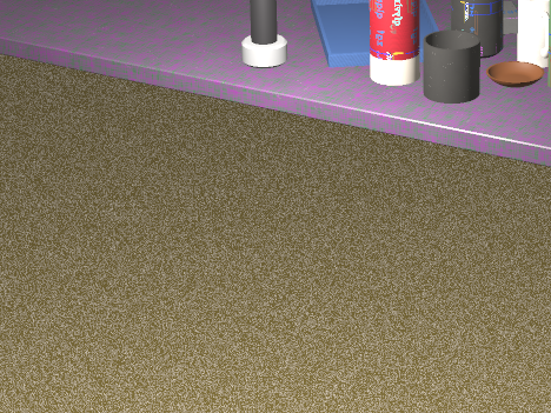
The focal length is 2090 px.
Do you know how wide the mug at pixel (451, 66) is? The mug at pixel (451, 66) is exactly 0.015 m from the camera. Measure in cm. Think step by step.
0.015 m can't be right, so I'll go by the picture.
Depth ≈ 307.6 cm
Edge pixels: (424, 66), (479, 66)
Size in the image = 479 - 424 = 55 px
True size = depth × size in the image / focal length = 307.6 × 55 / 2090 = 8.1 cm
